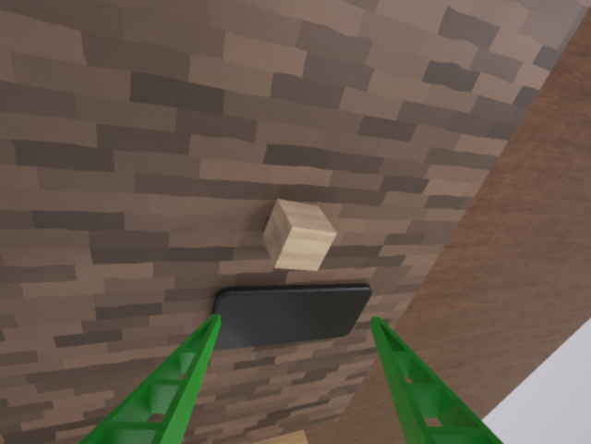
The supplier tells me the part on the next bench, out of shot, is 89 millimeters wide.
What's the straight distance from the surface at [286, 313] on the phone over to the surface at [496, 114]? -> Estimated: 218 millimeters.
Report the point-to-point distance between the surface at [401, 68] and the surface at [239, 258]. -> I get 159 millimeters.
